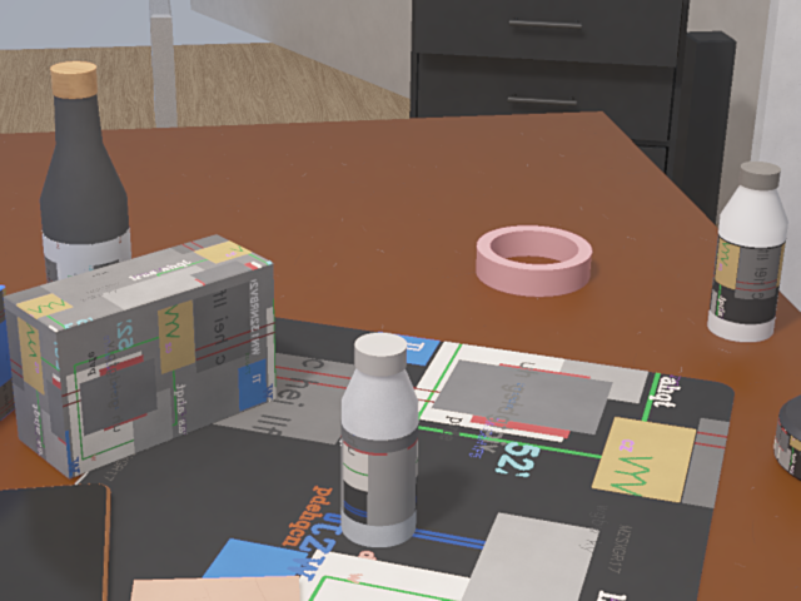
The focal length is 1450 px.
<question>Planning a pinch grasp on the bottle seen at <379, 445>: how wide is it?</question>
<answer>Approx. 4.4 cm.</answer>
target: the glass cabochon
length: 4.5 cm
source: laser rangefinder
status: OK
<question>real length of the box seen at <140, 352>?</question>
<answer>Approx. 18 cm.</answer>
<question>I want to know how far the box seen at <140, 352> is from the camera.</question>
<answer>Approx. 93.8 cm.</answer>
